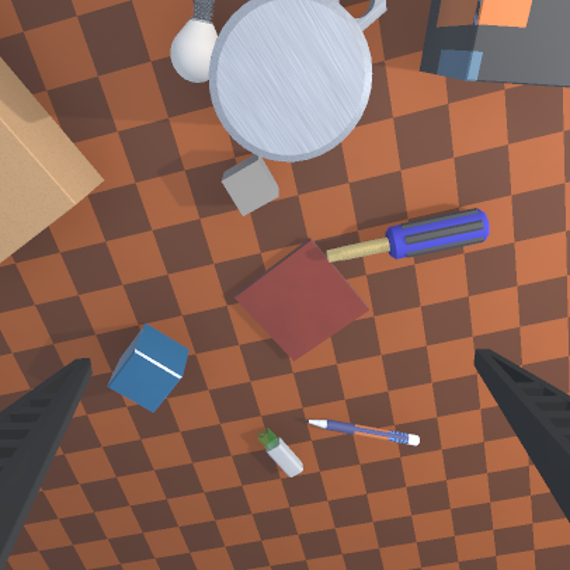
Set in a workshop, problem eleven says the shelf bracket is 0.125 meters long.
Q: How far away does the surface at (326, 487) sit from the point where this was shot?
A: Roughly 0.486 meters.
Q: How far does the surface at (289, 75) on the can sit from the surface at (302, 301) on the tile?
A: Looks like 0.195 meters.
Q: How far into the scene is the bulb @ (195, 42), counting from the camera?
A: Depth: 0.299 meters.
